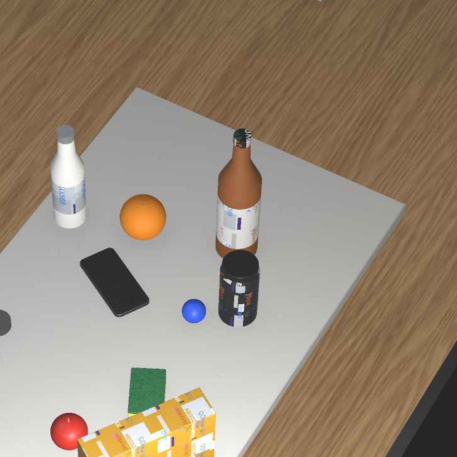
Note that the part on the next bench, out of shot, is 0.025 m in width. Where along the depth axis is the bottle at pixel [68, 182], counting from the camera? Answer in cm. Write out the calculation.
Real size ≈ 5.8 cm
Edges: (51, 177), (84, 175)
Size in pixels = sqrt((84 - 51)^2 + (177 - 175)^2) = 33 px
Focal length ≈ 1910 px
Depth = focal length * real size / size in pixels = 1910 * 5.8 / 33 = 335.7 cm
